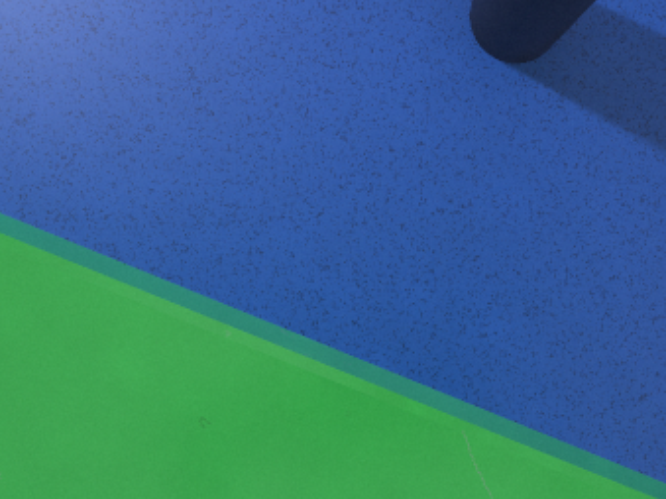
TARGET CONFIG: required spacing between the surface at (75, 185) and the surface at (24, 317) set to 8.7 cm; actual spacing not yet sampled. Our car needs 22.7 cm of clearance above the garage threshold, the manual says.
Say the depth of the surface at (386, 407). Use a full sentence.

The camera sees the surface at (386, 407) at a depth of 17 cm.

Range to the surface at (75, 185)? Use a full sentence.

The distance between the lens and the surface at (75, 185) is 92.2 cm.

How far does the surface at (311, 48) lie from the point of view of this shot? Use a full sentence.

The z-distance from the camera to the surface at (311, 48) is 91.1 cm.

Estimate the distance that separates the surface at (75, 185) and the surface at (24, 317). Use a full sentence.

The vector from the surface at (75, 185) to the surface at (24, 317) has a length of 77.6 cm.

